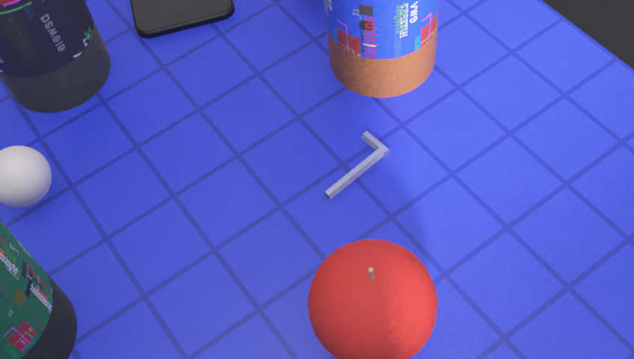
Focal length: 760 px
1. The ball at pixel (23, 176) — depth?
Approx. 474 millimeters
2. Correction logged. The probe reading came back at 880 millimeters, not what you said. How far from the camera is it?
880 millimeters
